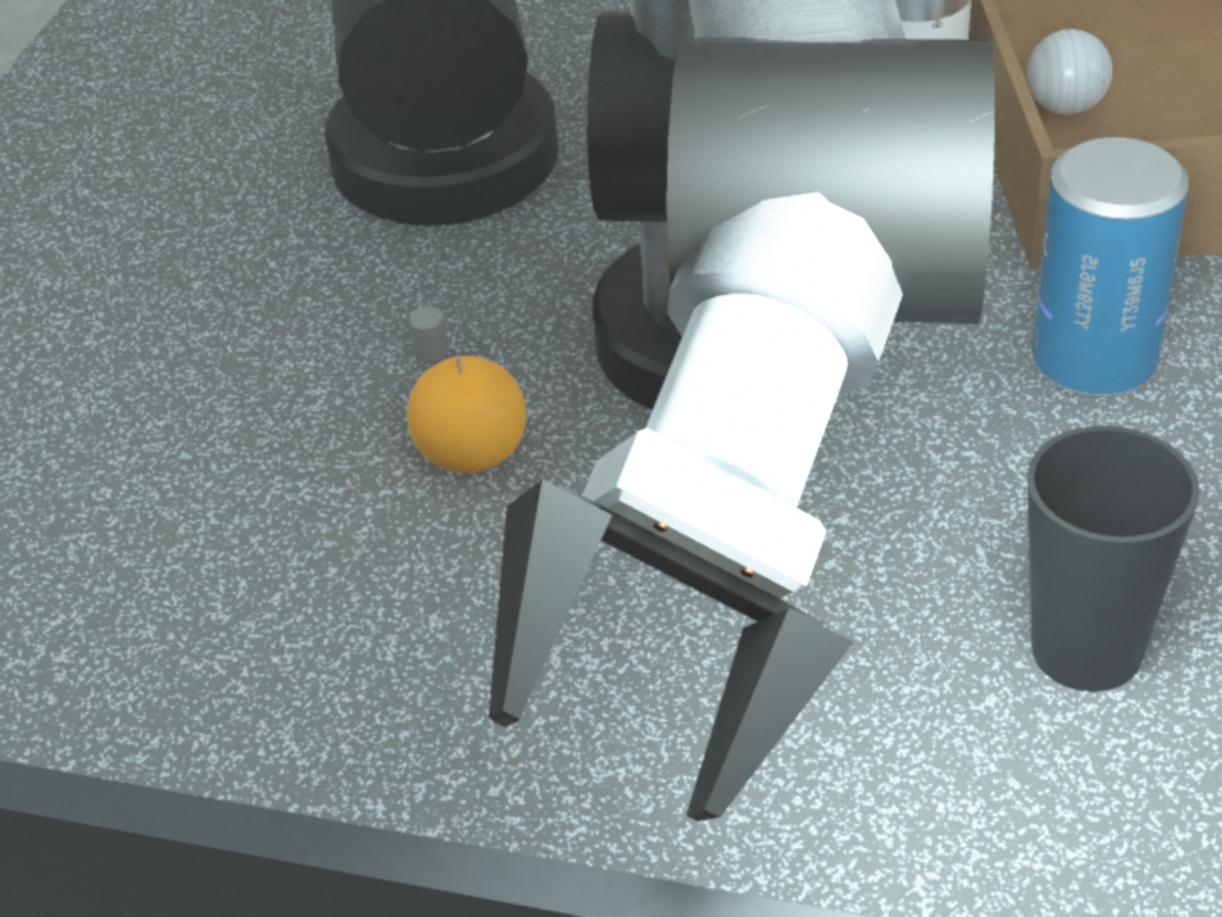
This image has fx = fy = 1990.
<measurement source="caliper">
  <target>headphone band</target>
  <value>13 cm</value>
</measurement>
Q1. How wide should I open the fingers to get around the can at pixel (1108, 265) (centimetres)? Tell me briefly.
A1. 6.4 cm wide.

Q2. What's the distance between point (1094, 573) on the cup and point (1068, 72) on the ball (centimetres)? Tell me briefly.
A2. Around 45.7 cm.

